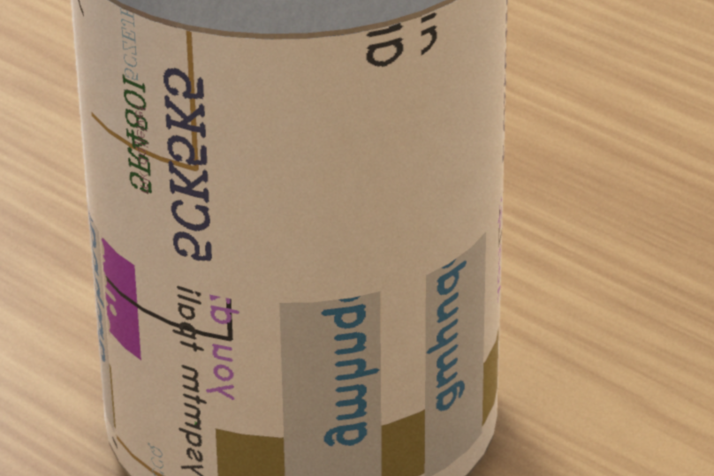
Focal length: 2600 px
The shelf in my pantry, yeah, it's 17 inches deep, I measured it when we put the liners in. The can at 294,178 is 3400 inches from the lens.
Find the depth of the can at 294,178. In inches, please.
3400 inches can't be right. It looks like about 16.5 inches.

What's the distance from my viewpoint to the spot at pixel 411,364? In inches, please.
Roughly 17.6 inches from the viewpoint.

